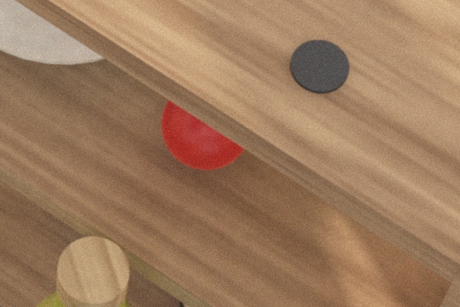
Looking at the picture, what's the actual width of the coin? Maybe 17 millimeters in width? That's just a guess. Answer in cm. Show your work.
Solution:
Distance ~ 78.6 cm
Edge pixels: (290, 66), (348, 66)
Span in the image = 348 - 290 = 58 px
Focal length ~ 2150 px
Real span = distance * span in the image / focal length = 78.6 * 58 / 2150 = 2.1 cm
